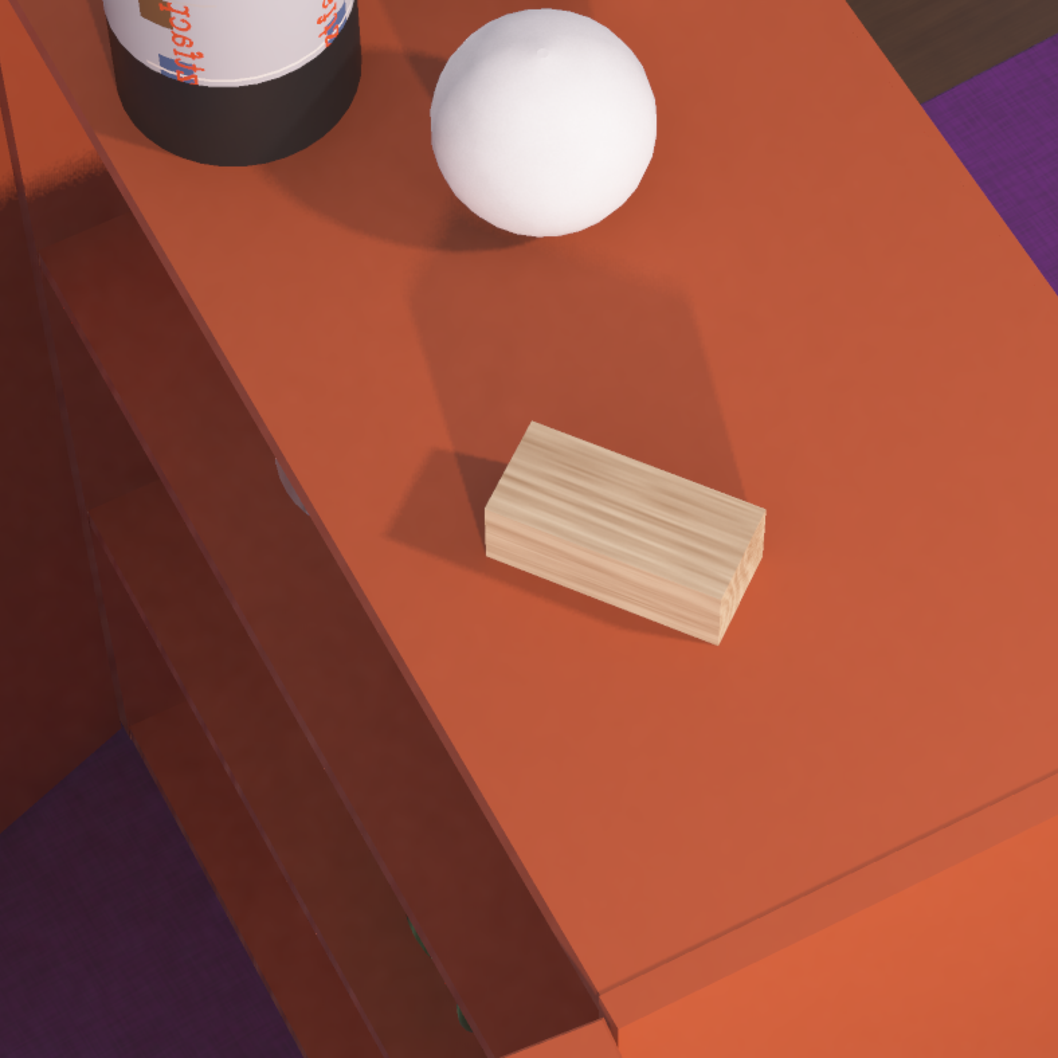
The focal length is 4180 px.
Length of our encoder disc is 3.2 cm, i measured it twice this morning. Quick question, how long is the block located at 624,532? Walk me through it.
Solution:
Distance from the camera ≈ 117.0 cm
Edge pixels: (499, 483), (749, 580)
Size in the image = √((749 - 499)² + (580 - 483)²) = 268 px
Real size = distance from the camera × size in the image / focal length = 117.0 × 268 / 4180 = 7.5 cm
